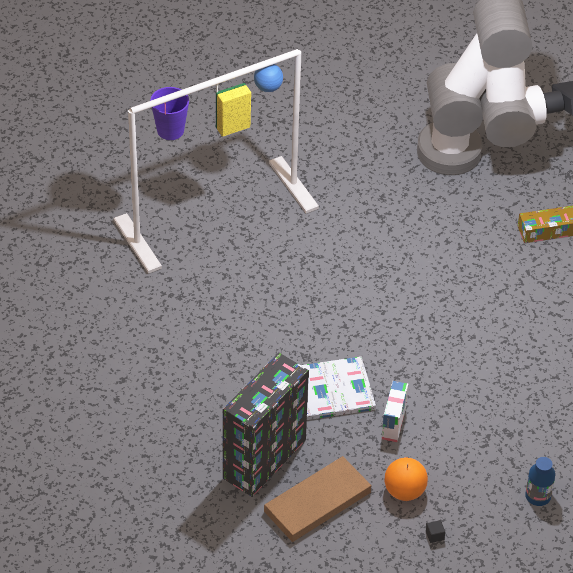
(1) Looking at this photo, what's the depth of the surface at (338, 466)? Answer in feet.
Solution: about 13 ft
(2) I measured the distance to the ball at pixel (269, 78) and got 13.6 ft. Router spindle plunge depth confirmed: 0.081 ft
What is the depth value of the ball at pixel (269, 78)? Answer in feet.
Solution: 13.6 ft
